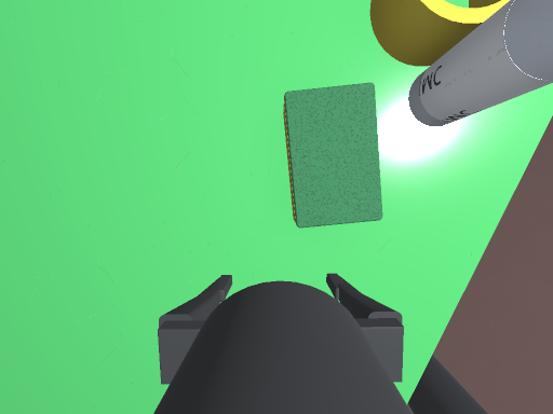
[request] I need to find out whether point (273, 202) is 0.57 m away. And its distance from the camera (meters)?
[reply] approximately 0.196 m
